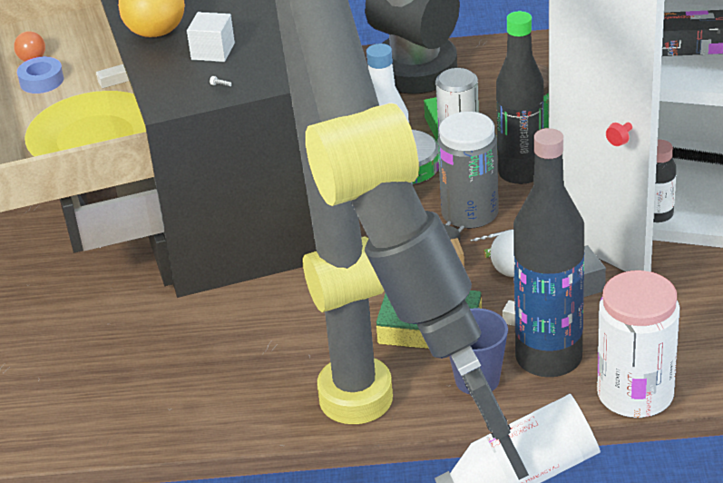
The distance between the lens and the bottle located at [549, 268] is 5.6 ft.
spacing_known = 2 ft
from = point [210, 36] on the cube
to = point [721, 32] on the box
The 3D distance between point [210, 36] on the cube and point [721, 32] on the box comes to 2 ft.
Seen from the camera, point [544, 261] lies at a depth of 5.8 ft.
